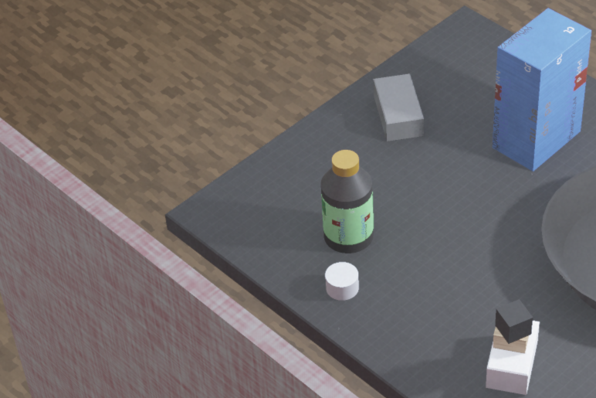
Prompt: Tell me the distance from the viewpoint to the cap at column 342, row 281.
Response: Approx. 5.6 ft

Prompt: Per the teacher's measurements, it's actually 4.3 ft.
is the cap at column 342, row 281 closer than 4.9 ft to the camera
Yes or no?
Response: Yes

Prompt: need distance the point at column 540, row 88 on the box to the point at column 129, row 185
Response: Approx. 4 ft

